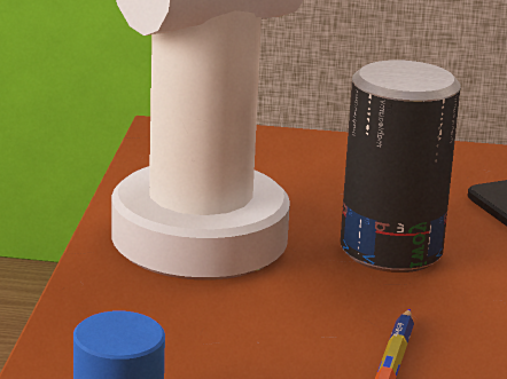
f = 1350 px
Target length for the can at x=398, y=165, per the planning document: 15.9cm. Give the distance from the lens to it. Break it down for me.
Real span ≈ 13.3 cm
Opposite edges: (391, 272), (407, 60)
Span in pixels = √((407 - 391)² + (272 - 60)²) = 213 px
Distance from the camera = focal length · real span / span in pixels = 1350 · 13.3 / 213 = 84.3 cm
